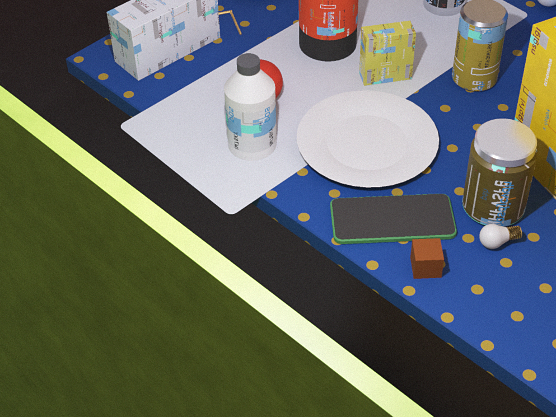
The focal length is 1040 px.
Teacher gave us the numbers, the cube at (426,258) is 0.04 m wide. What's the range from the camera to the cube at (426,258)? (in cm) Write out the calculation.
True span: about 4.0 cm (as stated)
Edge pixels: (410, 259), (443, 257)
Span in the image = sqrt((443 - 410)^2 + (259 - 257)^2) = 33 px
Depth = focal length * true span / span in the image = 1040 * 4.0 / 33 = 126.1 cm
